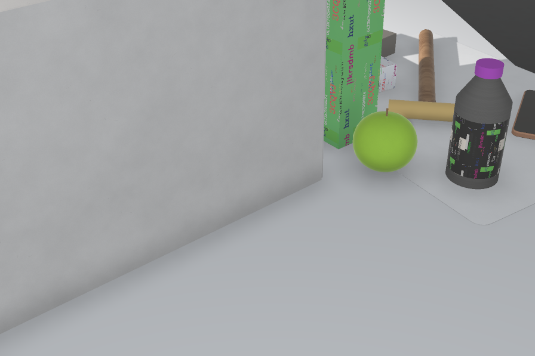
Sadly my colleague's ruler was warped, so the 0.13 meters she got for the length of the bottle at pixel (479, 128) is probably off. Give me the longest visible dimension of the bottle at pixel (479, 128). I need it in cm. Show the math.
Depth ≈ 74.8 cm
Edge pixels: (468, 188), (491, 58)
Apparent size = sqrt((491 - 468)^2 + (188 - 58)^2) = 132 px
Focal length ≈ 640 px
Actual size = depth * apparent size / focal length = 74.8 * 132 / 640 = 15.4 cm
